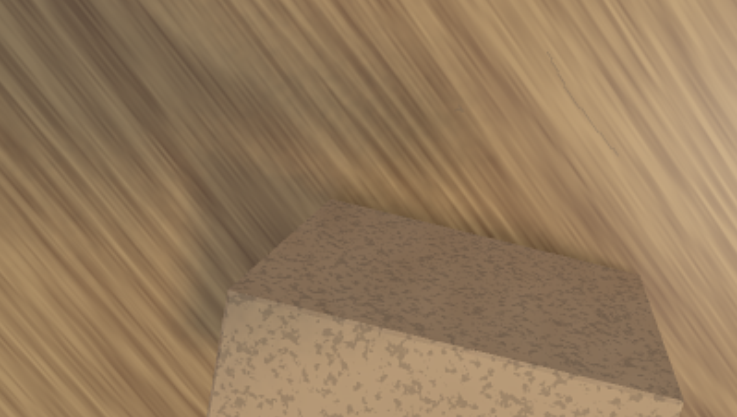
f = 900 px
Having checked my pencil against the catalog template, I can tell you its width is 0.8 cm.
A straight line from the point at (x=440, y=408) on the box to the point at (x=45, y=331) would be 16.8 cm long.
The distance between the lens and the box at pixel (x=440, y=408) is 18.5 cm.
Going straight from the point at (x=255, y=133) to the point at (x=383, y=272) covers 7.8 cm.
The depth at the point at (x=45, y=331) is 30.5 cm.
